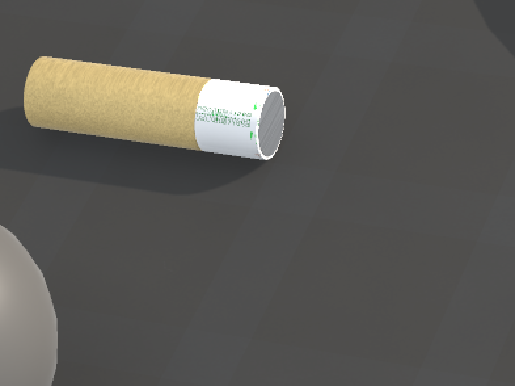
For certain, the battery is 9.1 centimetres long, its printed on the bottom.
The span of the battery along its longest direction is 9.1 centimetres.
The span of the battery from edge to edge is 2.4 centimetres.
